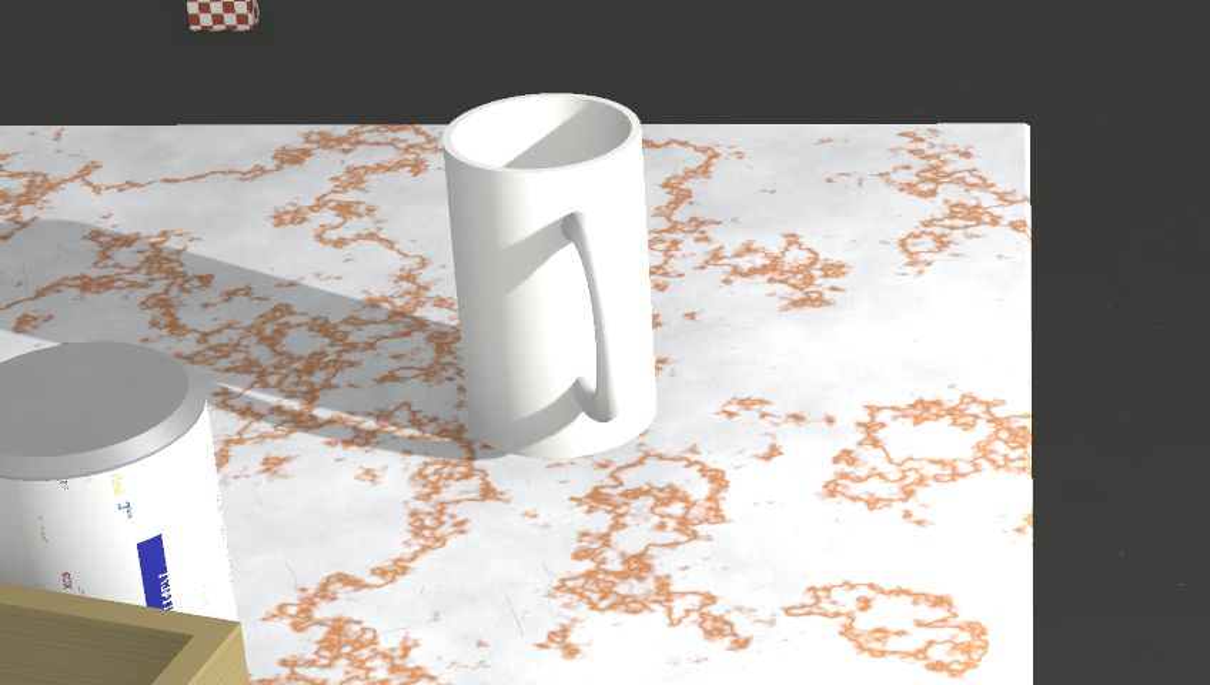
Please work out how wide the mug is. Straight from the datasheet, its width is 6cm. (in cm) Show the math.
Real size = 6.0 cm (your figure)
There's nothing to calculate: the width is 6.0 cm.
